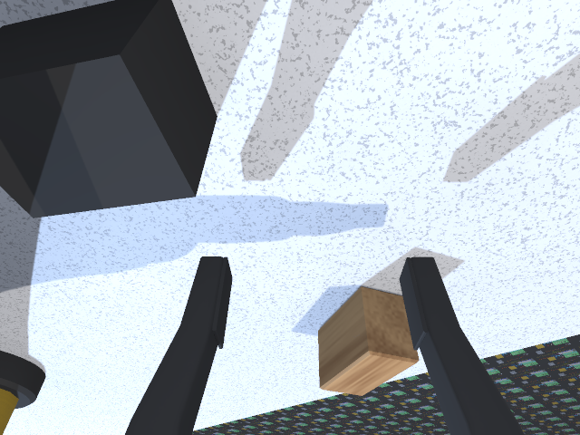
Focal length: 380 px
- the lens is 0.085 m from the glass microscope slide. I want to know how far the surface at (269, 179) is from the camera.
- approximately 0.146 m
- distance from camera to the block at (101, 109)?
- approximately 0.082 m
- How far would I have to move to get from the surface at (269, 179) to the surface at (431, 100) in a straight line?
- approximately 0.063 m
